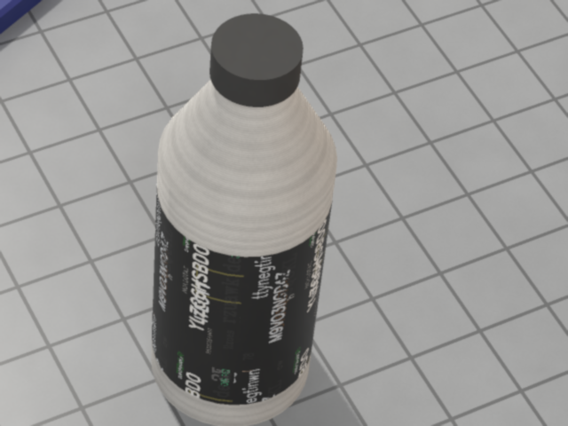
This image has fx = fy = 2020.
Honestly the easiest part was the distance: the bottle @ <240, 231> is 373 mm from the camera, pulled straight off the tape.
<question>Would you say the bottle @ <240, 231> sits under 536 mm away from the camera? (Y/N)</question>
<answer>Y</answer>
